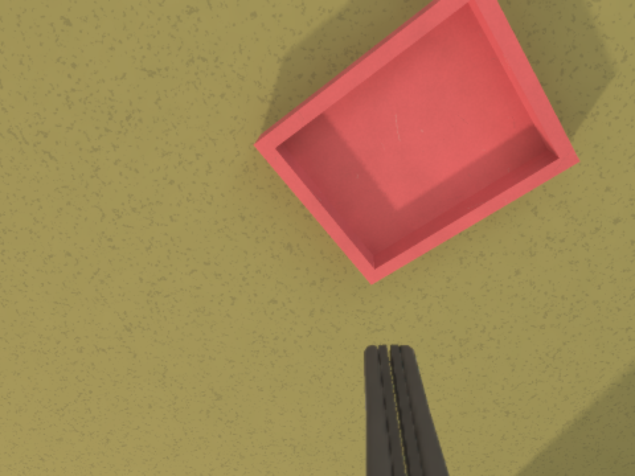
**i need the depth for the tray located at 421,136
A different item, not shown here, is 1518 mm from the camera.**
170 mm.

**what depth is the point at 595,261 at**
192 mm.

